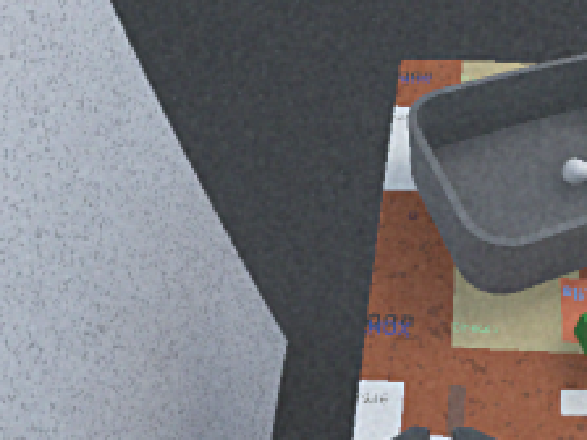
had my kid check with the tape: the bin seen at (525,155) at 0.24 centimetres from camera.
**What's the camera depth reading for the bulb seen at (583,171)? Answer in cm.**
47.8 centimetres

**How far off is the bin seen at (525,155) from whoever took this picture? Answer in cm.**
Roughly 52.8 centimetres. The 0.24 centimetres figure must have the wrong number or unit.

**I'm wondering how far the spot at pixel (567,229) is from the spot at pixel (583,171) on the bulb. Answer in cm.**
11.7 centimetres

